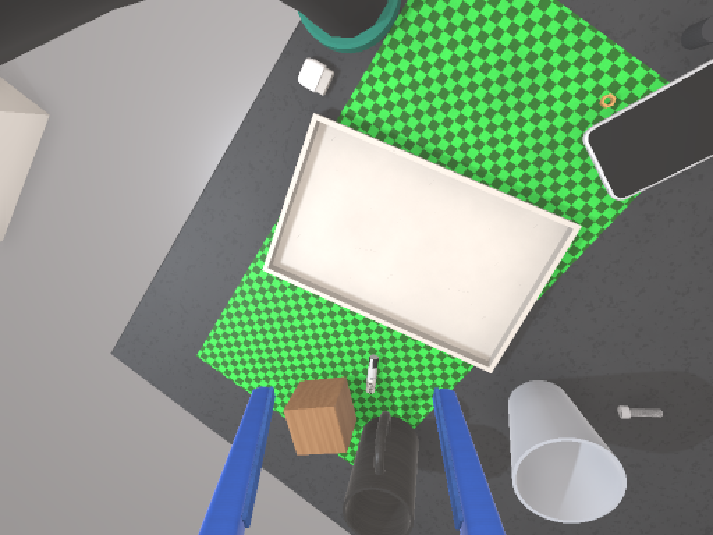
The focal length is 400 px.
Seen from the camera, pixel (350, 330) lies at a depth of 44cm.
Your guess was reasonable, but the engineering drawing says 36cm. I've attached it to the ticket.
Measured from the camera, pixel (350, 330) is 36cm away.
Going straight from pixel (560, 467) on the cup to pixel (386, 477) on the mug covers 14cm.
